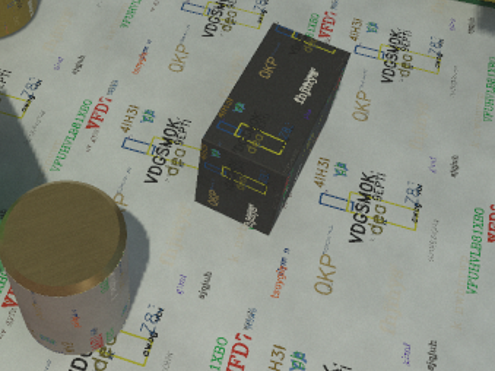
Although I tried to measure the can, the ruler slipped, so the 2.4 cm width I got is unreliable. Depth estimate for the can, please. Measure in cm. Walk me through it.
Actual size ~ 6.9 cm
Endpoints: (11, 289), (126, 245)
Size in pixels = sqrt((126 - 11)**2 + (289 - 245)**2) = 123 px
Focal length ~ 720 px
Distance = focal length * actual size / size in pixels = 720 * 6.9 / 123 = 40.4 cm
